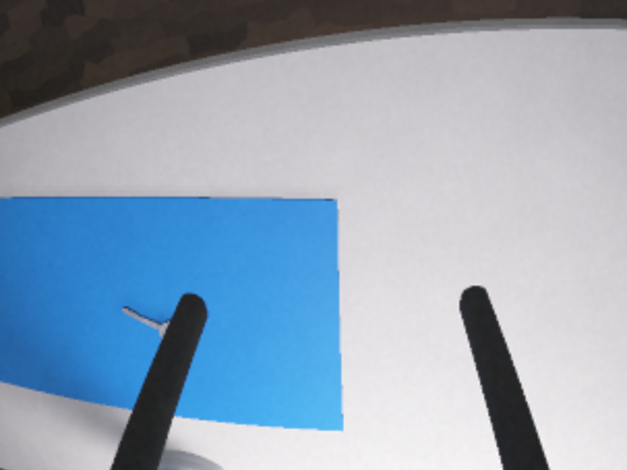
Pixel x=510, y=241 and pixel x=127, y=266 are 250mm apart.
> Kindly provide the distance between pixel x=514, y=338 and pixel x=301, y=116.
213mm
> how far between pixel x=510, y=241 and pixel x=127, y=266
Straight line: 250mm.
